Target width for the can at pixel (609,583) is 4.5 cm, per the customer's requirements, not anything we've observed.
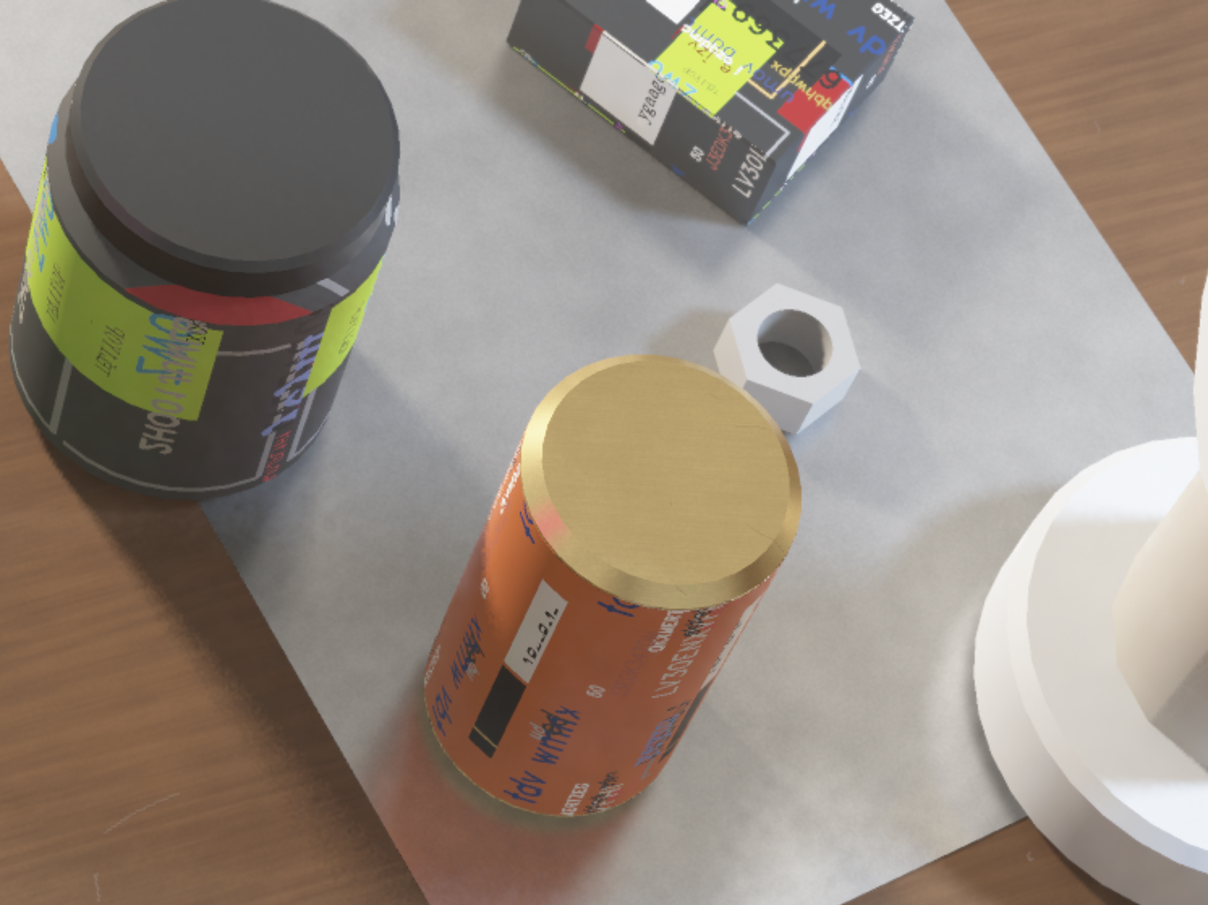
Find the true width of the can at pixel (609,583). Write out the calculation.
Depth ≈ 96.2 cm
Edge pixels: (485, 525), (732, 648)
Apparent size = √((732 - 485)² + (648 - 525)²) = 276 px
Focal length ≈ 4150 px
Real size = depth · apparent size / focal length = 96.2 · 276 / 4150 = 6.4 cm
